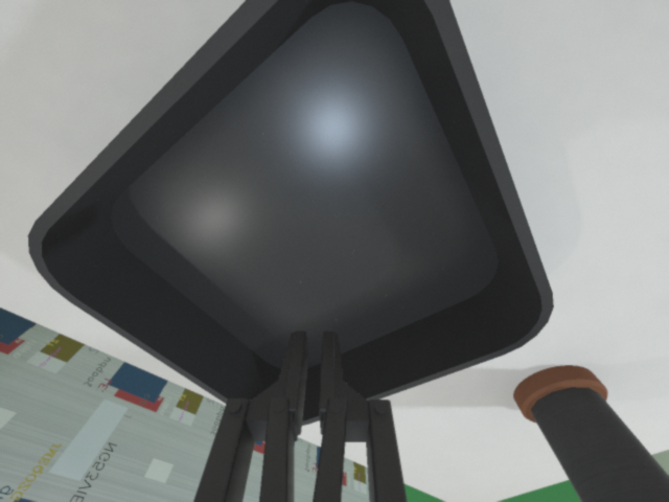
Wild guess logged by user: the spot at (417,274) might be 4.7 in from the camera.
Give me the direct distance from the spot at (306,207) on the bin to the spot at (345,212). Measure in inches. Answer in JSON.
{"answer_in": 1.2}
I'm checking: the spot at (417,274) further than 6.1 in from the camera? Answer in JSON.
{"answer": true}
